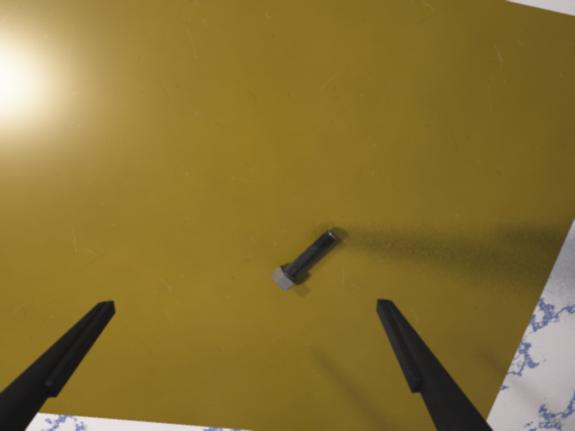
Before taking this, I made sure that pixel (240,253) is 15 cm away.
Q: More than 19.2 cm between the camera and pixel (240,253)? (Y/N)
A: N
